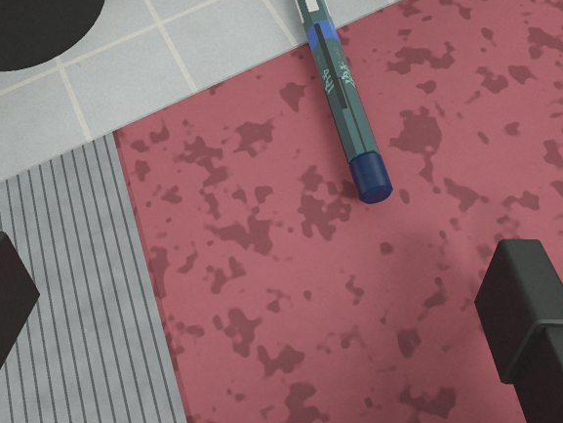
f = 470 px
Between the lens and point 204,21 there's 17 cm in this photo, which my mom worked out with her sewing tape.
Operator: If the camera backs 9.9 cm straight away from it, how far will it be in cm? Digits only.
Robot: 26.9
